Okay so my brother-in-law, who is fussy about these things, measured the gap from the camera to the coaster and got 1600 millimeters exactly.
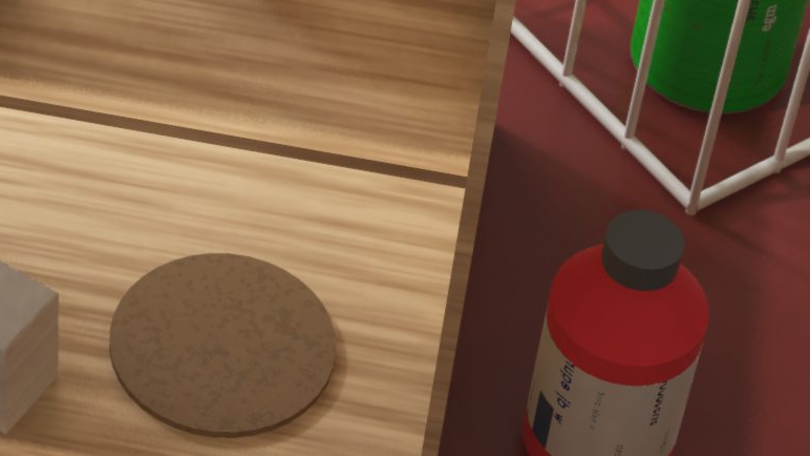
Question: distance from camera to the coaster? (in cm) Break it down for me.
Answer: Depth = 160.0 cm, as given
So the depth is 160.0 cm.
